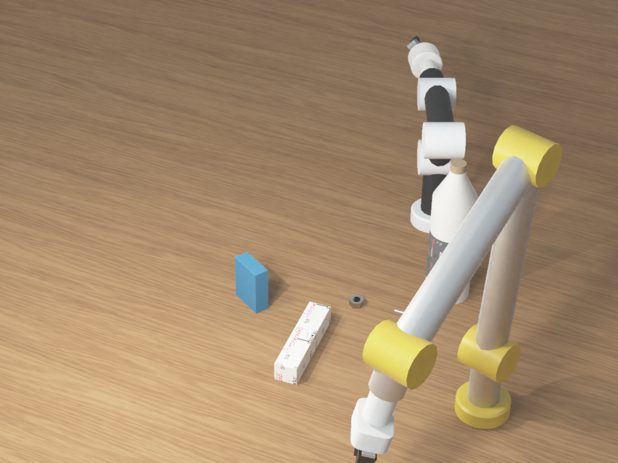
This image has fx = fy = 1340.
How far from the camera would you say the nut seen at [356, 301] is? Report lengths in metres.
2.67 meters

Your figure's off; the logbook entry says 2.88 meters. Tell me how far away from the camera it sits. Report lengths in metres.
2.88 meters

